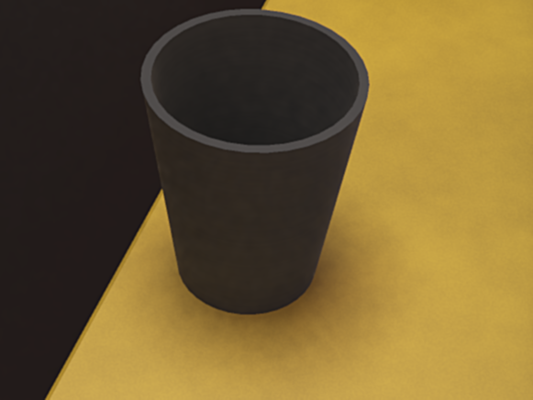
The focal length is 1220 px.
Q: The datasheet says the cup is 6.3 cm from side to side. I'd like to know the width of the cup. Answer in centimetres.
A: In reality, the cup is 6.3 cm wide.
